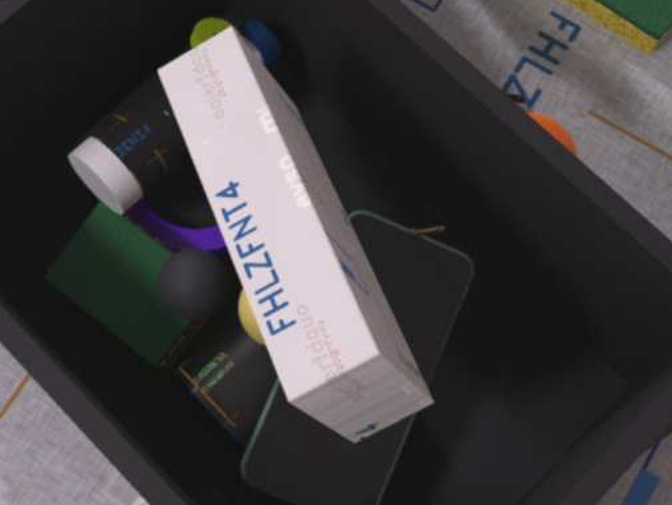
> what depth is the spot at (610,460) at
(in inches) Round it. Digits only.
20
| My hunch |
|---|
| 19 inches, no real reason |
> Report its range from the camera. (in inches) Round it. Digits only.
20
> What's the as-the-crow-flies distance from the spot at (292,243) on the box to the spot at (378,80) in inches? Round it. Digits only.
8
